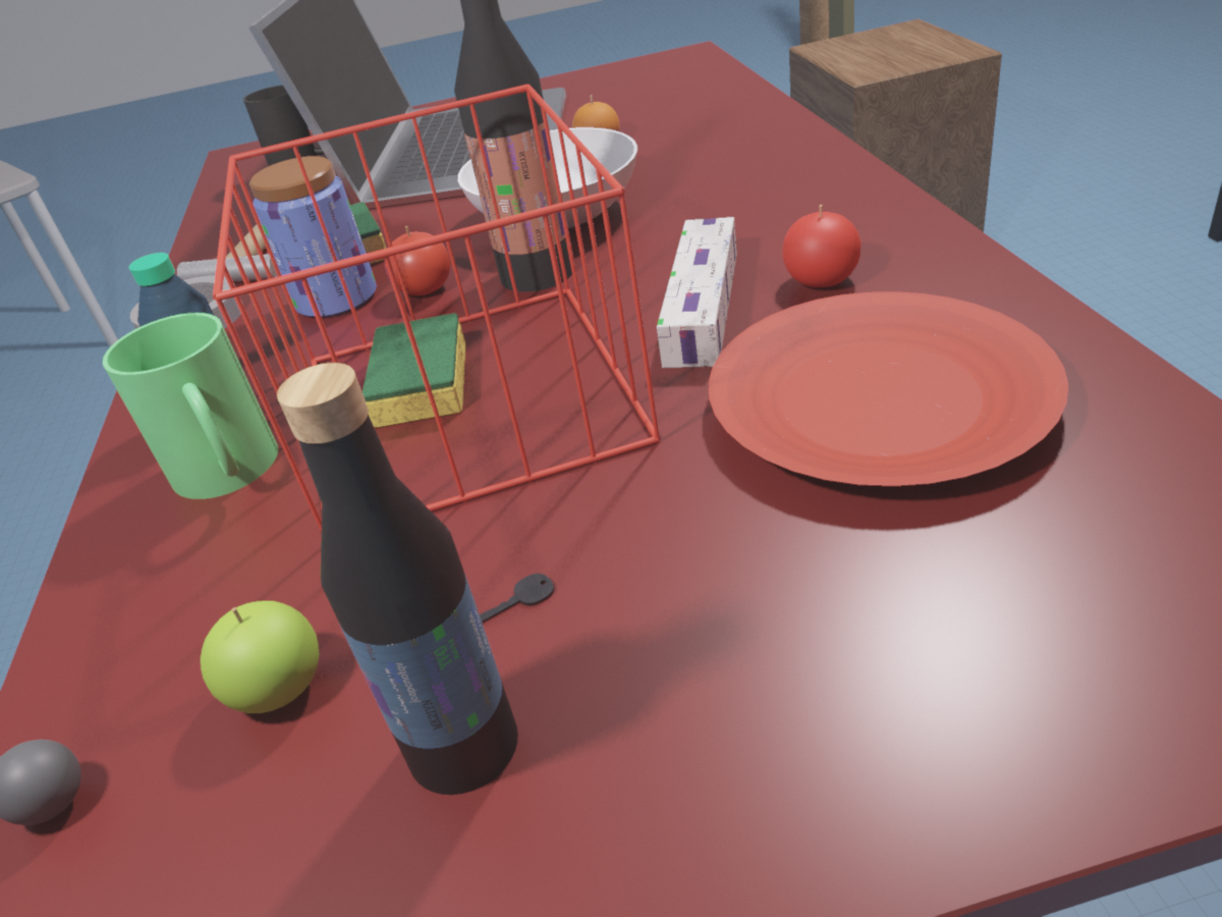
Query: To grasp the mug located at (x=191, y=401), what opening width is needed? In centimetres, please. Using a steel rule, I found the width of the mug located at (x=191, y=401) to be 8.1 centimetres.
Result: 8.1 centimetres
